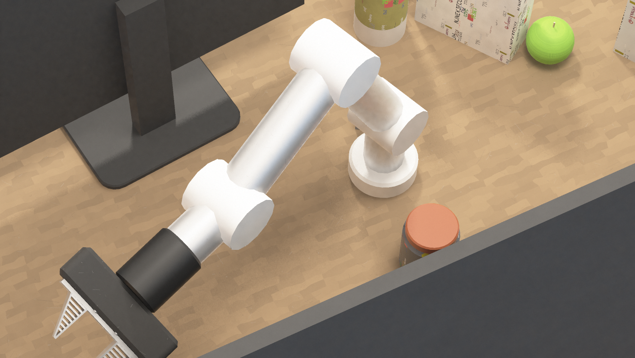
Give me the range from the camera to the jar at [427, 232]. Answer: 2.02 metres
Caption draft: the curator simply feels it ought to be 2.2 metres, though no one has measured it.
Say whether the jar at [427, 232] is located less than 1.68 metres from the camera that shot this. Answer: No
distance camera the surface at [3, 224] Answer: 2.12 metres
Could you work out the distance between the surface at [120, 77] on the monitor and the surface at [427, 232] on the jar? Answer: 0.46 metres
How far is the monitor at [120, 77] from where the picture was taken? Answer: 2.1 metres
